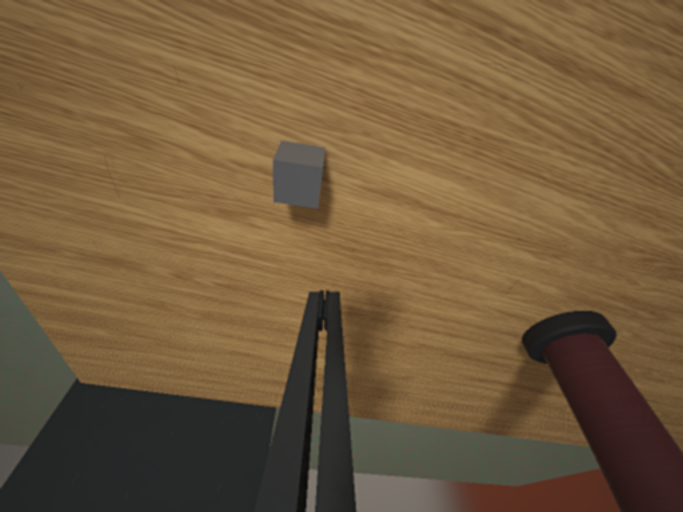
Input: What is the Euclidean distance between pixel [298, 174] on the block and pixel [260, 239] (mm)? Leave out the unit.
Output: 93
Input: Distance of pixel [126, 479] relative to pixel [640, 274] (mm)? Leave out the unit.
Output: 1204
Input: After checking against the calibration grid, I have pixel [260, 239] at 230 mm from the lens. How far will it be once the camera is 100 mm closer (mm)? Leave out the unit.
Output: 130
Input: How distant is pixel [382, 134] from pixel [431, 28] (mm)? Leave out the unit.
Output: 54
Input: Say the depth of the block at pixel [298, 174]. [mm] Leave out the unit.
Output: 160
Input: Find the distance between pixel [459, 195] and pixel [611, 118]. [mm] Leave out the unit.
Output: 90
